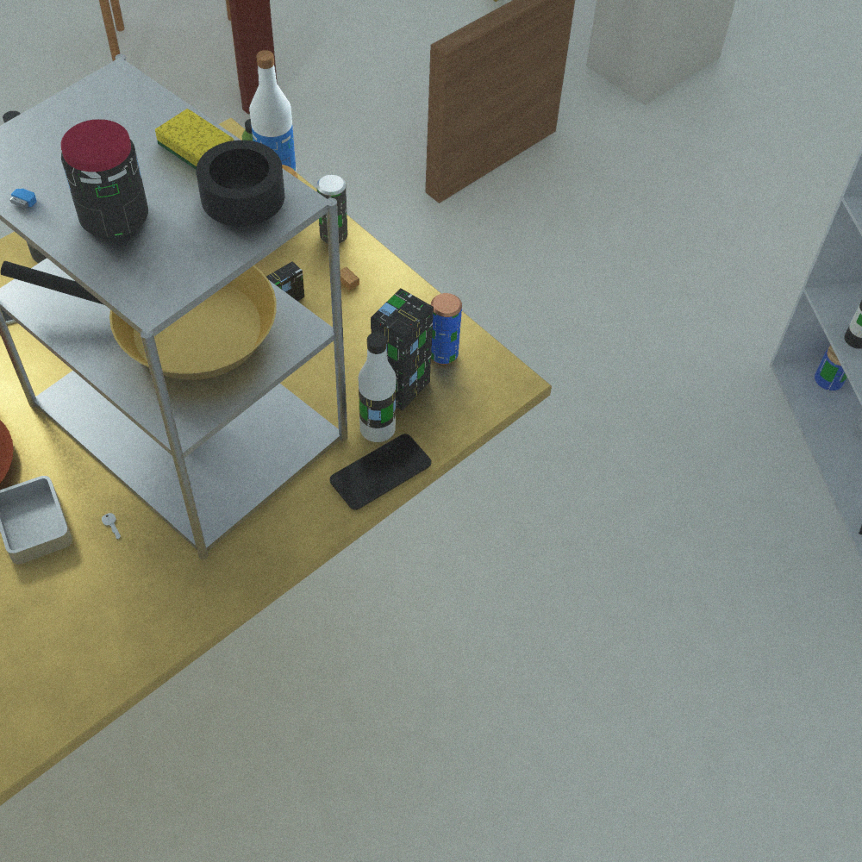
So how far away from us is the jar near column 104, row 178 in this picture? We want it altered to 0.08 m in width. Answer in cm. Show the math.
True size ≈ 8.6 cm
Endpoints: (69, 187), (139, 169)
Size in pixels = sqrt((139 - 69)^2 + (187 - 169)^2) = 72 px
Focal length ≈ 1180 px
Distance = focal length * true size / size in pixels = 1180 * 8.6 / 72 = 140.9 cm
